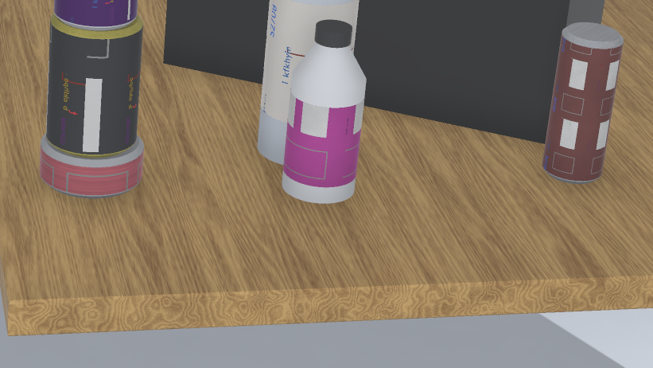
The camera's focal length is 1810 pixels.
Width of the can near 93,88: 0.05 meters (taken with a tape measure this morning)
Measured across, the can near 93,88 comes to 0.05 meters.
